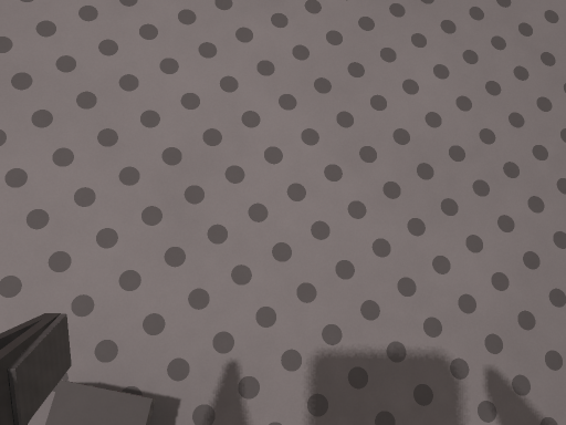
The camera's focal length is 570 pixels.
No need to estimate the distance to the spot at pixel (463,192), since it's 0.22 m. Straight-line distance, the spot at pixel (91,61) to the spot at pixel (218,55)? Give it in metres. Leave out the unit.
0.047
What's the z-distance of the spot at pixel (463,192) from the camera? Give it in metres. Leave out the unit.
0.22
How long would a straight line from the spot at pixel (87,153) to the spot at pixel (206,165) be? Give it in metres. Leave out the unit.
0.041
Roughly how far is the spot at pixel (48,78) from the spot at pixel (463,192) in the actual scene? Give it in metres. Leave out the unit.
0.161
